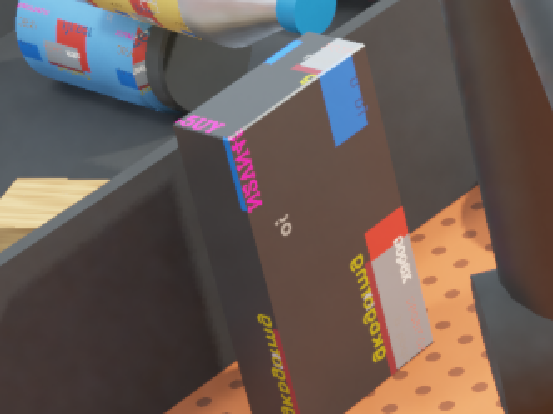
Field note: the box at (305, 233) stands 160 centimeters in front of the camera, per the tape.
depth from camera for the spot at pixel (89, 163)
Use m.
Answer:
1.97 m
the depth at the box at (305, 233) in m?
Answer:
1.6 m
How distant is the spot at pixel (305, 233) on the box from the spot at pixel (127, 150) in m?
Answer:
0.39 m
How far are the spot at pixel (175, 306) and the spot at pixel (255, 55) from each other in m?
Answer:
0.4 m
